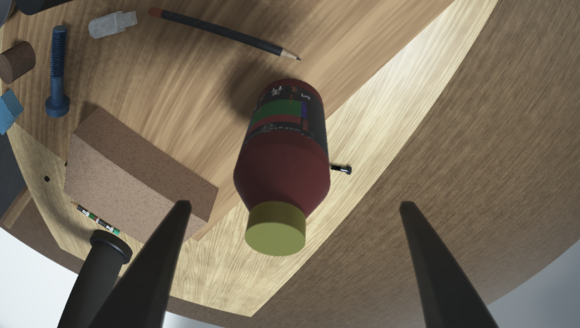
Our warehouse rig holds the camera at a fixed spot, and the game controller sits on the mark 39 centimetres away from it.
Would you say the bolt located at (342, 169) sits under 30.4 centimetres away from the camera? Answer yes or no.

Yes.

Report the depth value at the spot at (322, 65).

20.1 centimetres.

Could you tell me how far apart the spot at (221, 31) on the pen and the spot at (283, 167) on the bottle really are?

12 centimetres.

